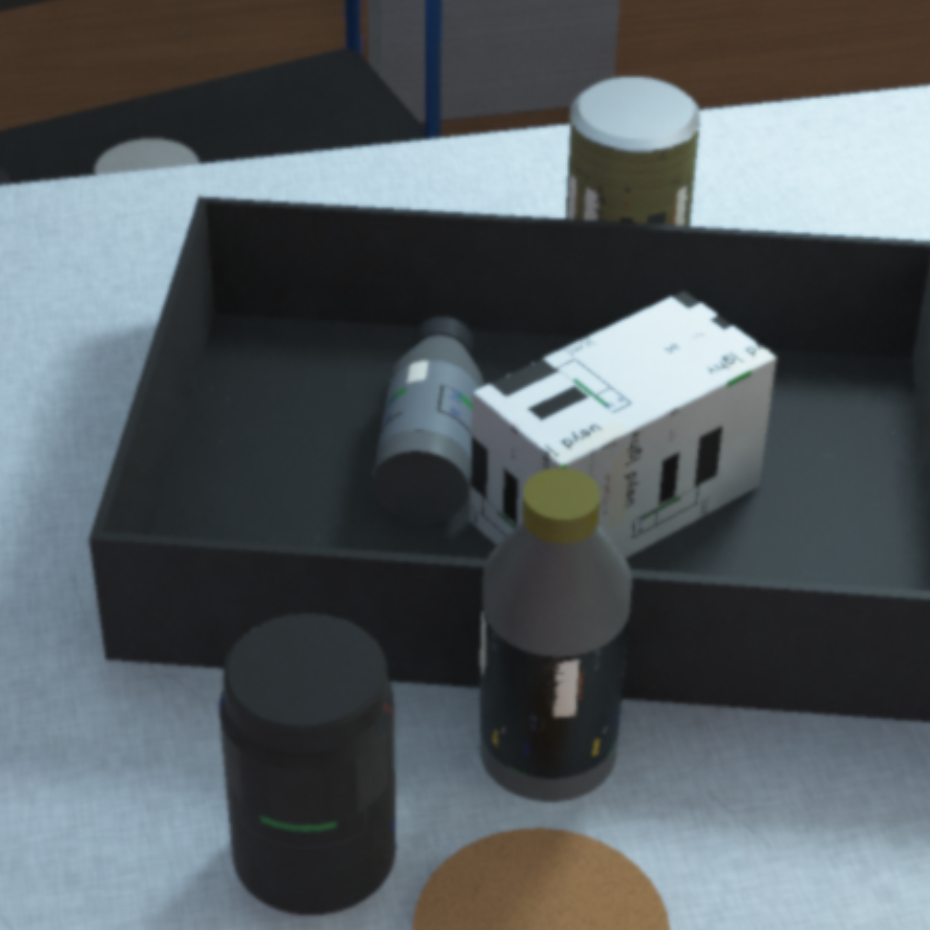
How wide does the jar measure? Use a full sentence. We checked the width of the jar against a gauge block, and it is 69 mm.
The true width of the jar is 69 mm.
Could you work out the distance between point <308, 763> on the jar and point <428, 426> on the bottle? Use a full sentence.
The distance from point <308, 763> on the jar to point <428, 426> on the bottle is 274 mm.
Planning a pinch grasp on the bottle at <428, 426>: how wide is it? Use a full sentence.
Edge to edge, the bottle at <428, 426> spans 43 mm.
